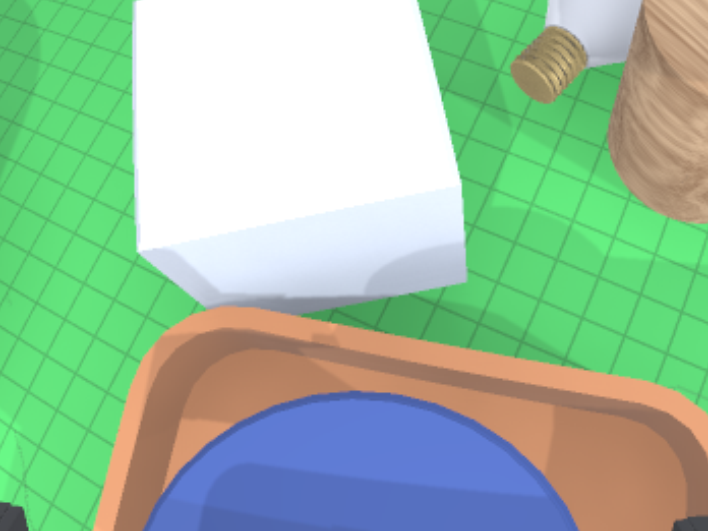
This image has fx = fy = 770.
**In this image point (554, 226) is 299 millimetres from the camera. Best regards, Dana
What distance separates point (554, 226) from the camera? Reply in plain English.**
Depth: 299 millimetres.

